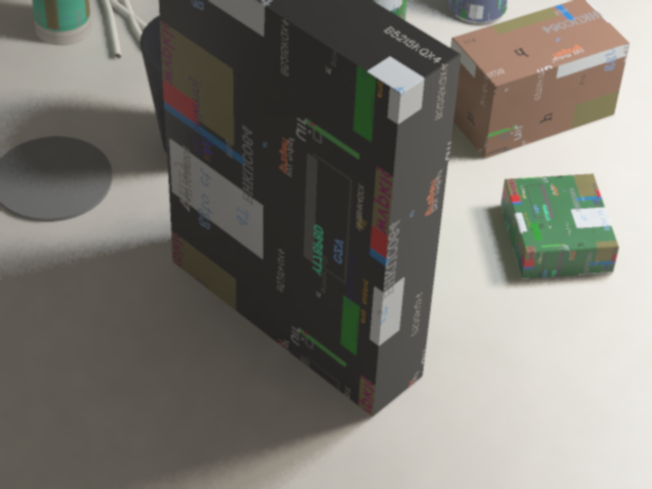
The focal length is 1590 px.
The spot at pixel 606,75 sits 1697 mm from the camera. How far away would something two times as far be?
That comes to 3394 mm.
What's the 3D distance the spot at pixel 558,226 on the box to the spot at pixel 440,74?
I get 415 mm.
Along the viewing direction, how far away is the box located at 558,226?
Depth: 1573 mm.
